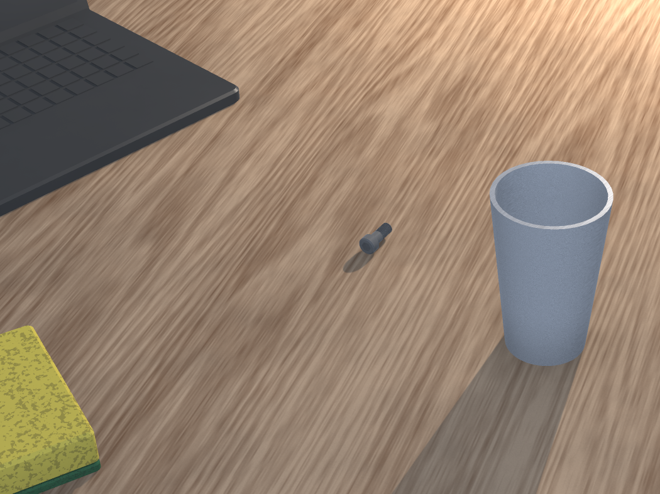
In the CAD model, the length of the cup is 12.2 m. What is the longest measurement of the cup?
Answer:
It looks closer to 12.2 cm, so I'd double-check that 12.2 m.
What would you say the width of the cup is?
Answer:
6.1 cm
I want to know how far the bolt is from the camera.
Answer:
96.6 cm
